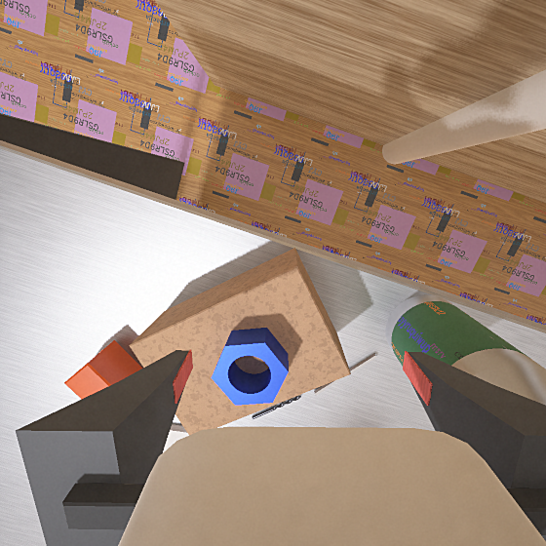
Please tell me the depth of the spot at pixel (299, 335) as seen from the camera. 19.1 centimeters
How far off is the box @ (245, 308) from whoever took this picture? 18.8 centimeters
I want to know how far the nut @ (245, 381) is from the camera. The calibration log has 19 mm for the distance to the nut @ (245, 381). I think there's been a mix-up: it looks like 19 centimeters, not 19 mm.
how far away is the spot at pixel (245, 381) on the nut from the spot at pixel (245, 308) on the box 4.5 centimeters
